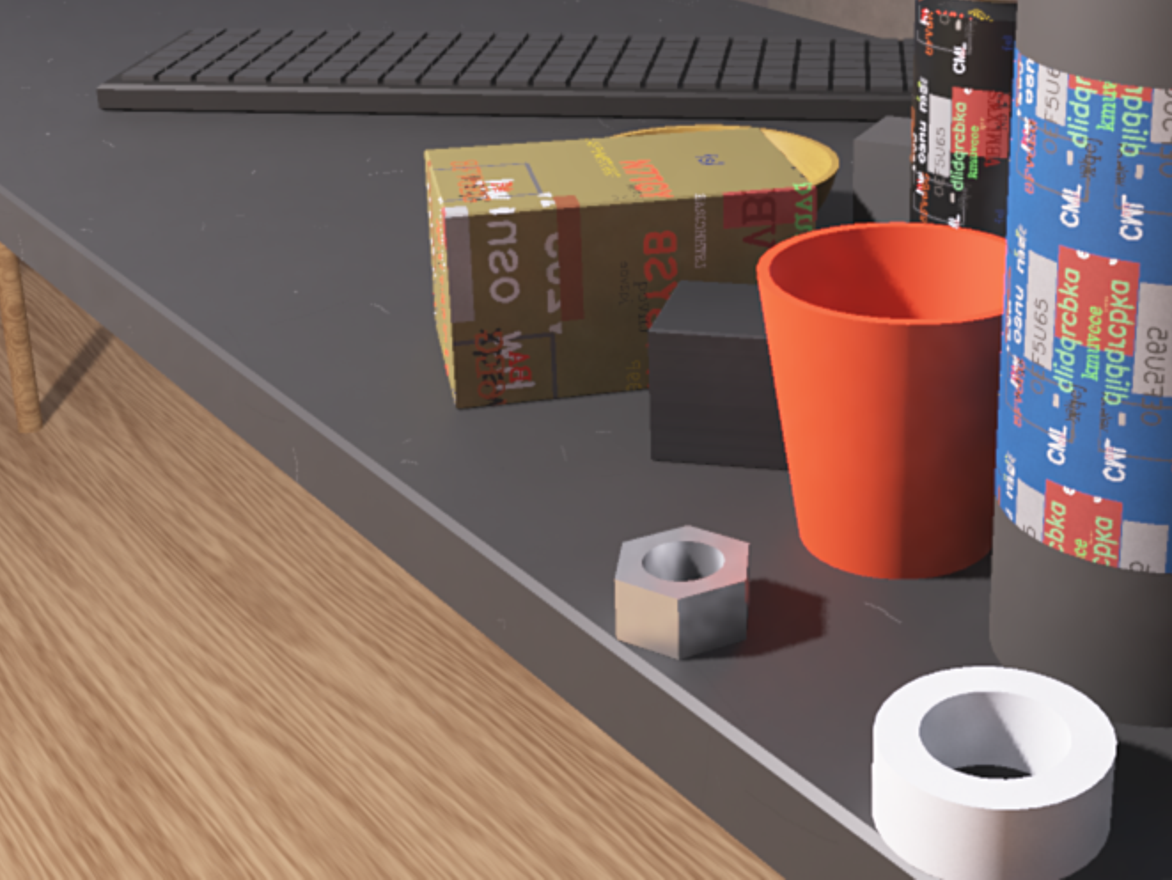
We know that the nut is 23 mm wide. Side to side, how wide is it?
23 mm.
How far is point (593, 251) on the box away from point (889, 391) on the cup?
~111 mm.
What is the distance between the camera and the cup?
~321 mm.
